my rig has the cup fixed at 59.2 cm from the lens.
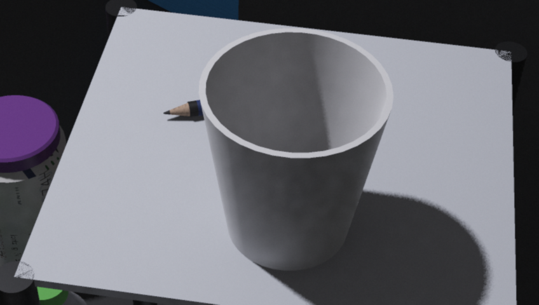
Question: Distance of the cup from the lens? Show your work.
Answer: Depth = 59.2 cm (from the question)
So the depth is 59.2 cm.
